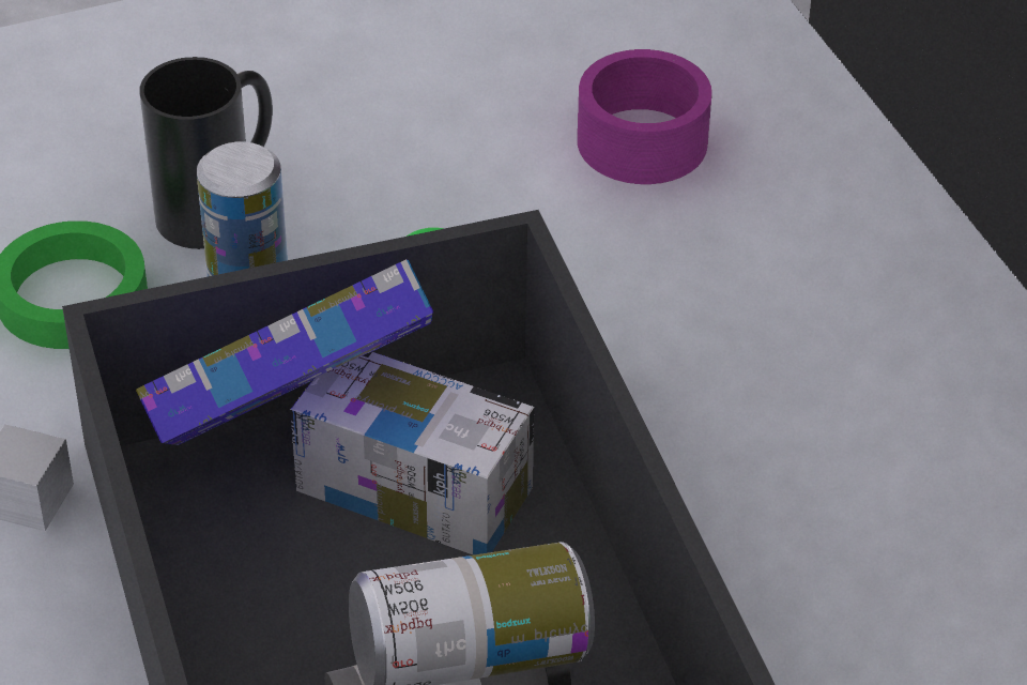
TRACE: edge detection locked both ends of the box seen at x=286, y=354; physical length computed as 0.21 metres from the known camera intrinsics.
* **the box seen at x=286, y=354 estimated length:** 0.21 metres
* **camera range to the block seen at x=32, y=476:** 1.79 metres
